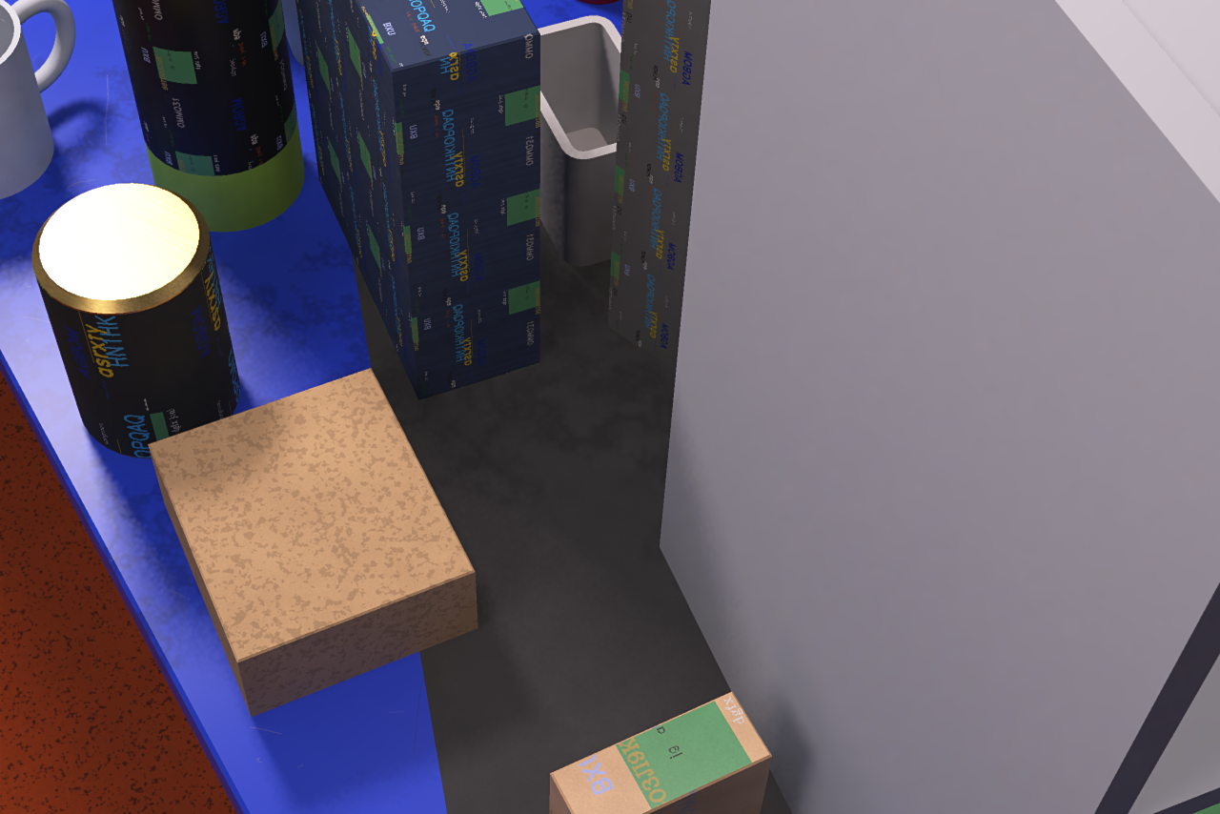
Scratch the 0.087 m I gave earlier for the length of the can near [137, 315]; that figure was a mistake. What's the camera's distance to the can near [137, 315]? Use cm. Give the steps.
Real size ≈ 11.4 cm
Edge pixels: (101, 188), (179, 433)
Apparent size = √((179 − 101)² + (433 − 188)²) = 257 px
Focal length ≈ 1880 px
Distance from the camera = focal length × real size / apparent size = 1880 × 11.4 / 257 = 83.4 cm
